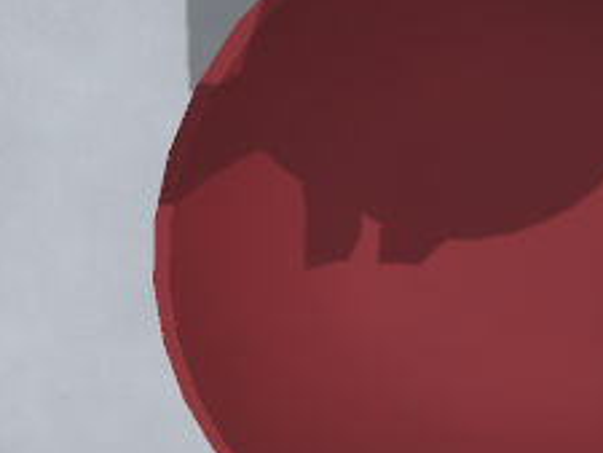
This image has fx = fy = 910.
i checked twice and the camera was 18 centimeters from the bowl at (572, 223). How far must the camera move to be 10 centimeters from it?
Going by the figure you gave, it's 8 centimeters.

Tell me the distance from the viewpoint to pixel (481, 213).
That's 18 centimeters.

